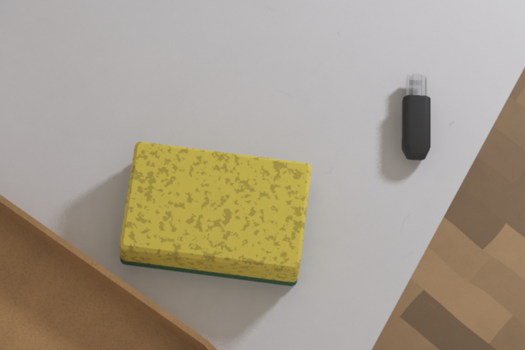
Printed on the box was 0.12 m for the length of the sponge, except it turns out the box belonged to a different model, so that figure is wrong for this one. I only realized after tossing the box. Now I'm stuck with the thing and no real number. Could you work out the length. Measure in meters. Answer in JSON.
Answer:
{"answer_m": 0.1}
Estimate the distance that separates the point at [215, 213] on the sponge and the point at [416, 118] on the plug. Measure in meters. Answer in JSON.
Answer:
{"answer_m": 0.14}
